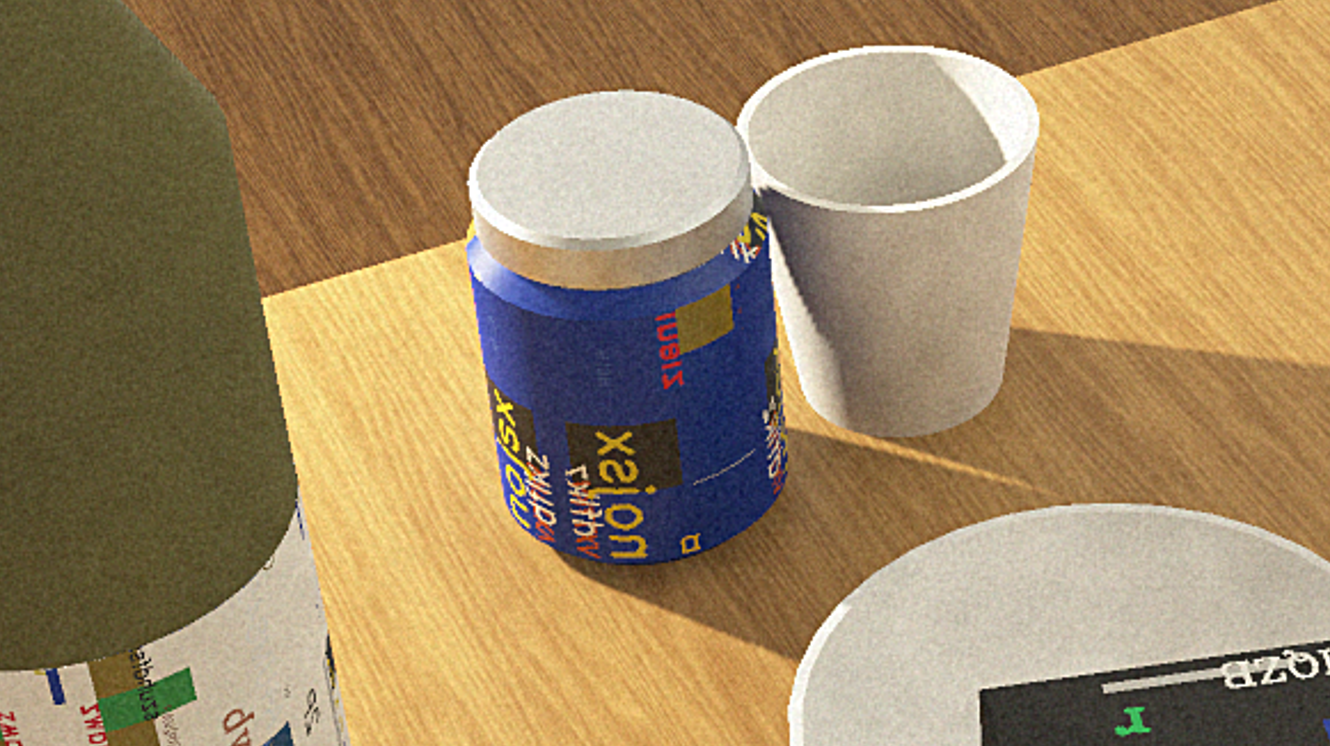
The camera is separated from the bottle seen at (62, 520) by 24 in.
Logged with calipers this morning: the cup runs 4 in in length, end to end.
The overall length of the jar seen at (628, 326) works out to 4.6 in.
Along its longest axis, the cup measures 4 in.
